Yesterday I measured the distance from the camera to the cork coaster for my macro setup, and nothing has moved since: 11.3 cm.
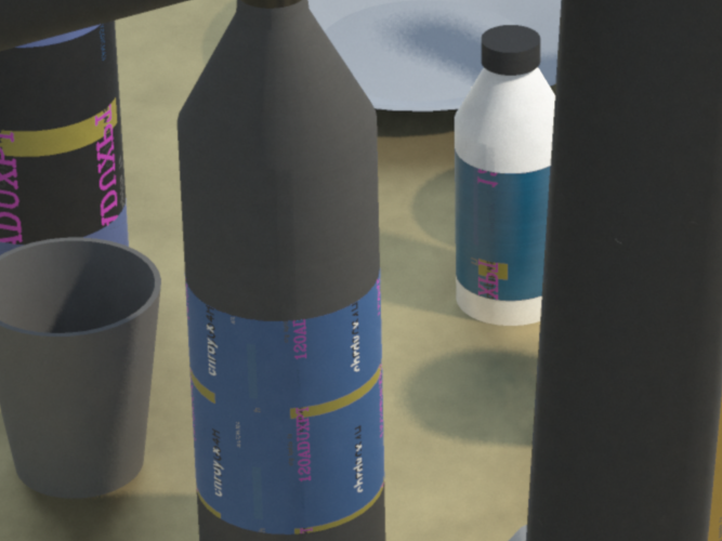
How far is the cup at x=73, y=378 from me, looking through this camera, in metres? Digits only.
1.79
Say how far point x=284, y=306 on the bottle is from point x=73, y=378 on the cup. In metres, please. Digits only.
0.16
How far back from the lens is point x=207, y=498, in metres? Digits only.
1.76
